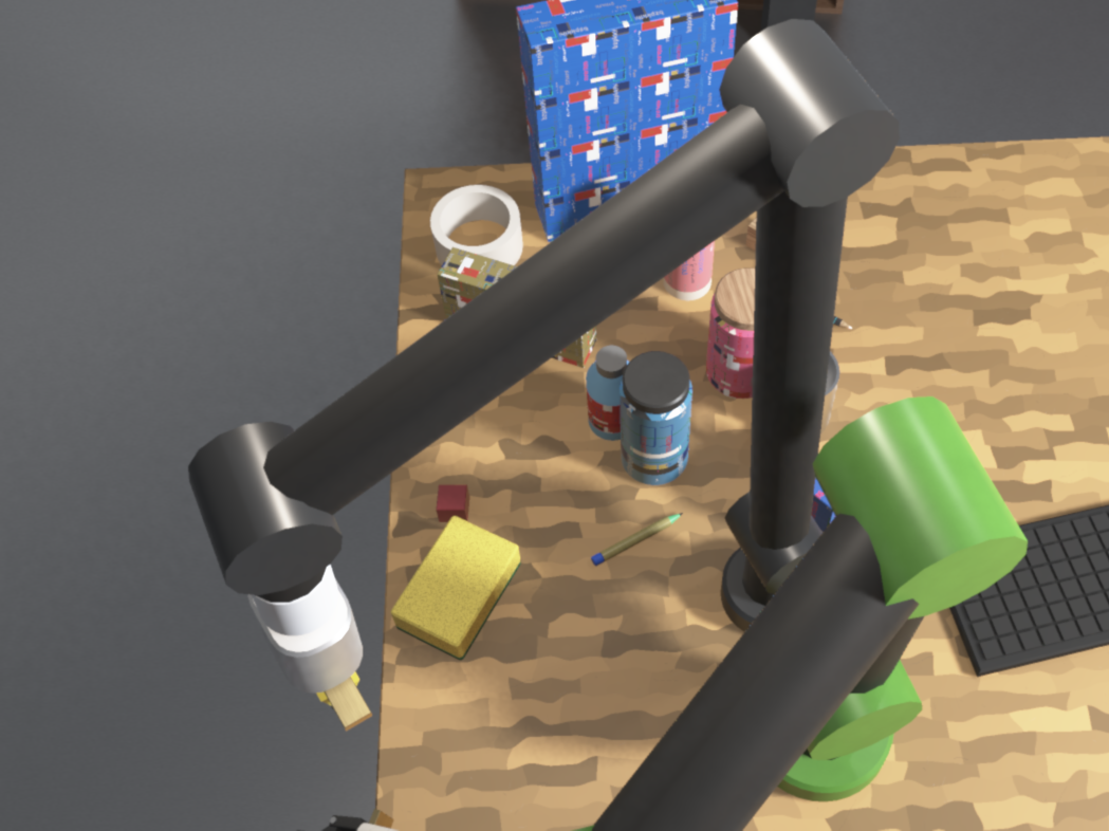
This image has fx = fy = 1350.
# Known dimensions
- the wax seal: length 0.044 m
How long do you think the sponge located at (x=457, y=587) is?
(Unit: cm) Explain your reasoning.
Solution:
Depth ~ 124.4 cm
Edges: (423, 641), (489, 532)
Size in the image = sqrt((489 - 423)**2 + (641 - 532)**2) = 127 px
Actual size = depth * size in the image / focal length = 124.4 * 127 / 1350 = 11.7 cm
